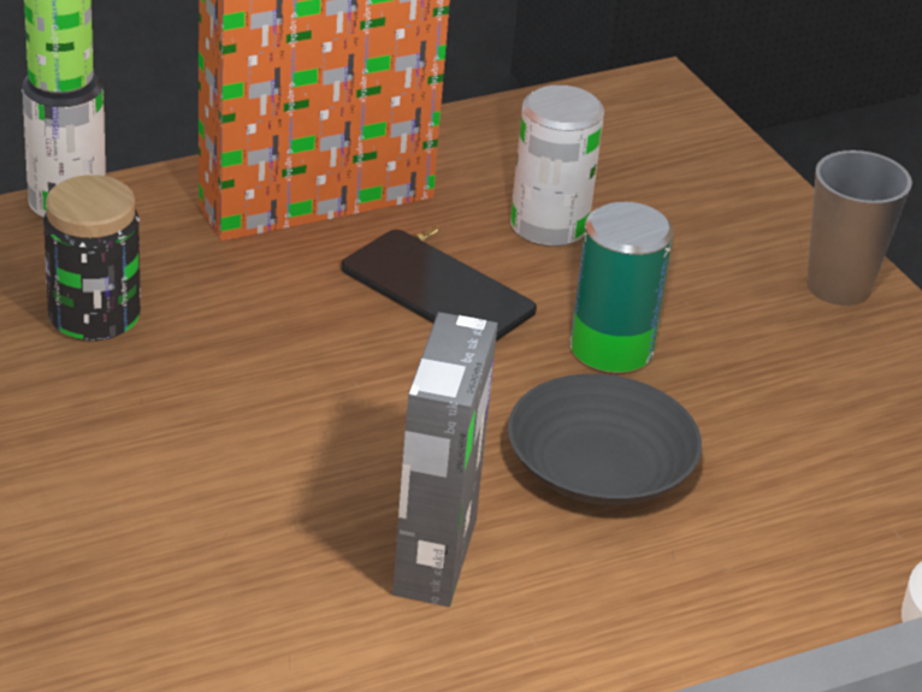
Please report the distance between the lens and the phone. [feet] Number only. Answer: 6
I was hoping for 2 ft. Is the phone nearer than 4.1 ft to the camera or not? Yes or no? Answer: no
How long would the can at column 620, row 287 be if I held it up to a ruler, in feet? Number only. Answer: 0.4
